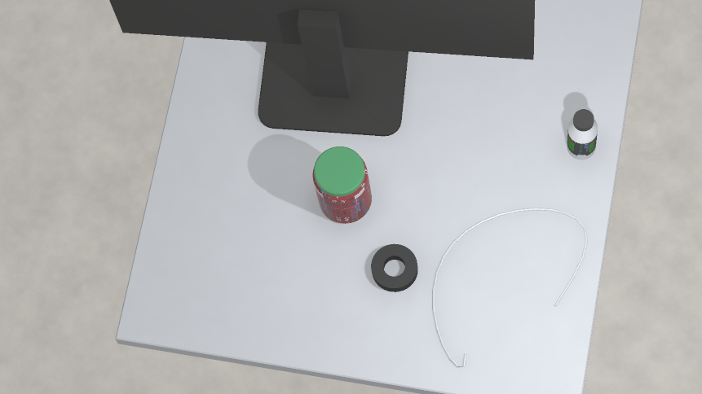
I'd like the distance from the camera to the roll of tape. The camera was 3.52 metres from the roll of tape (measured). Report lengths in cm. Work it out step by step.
Distance from the camera = 352.0 cm (from the question)
No estimate is needed, so the answer is 352.0 cm.
